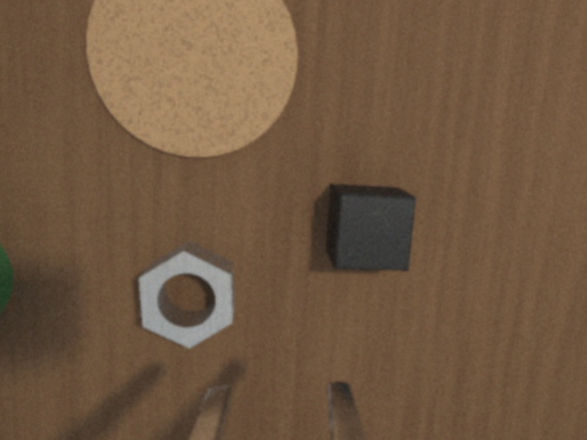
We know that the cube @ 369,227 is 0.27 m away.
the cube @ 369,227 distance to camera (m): 0.27
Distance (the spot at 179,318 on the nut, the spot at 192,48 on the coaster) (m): 0.14
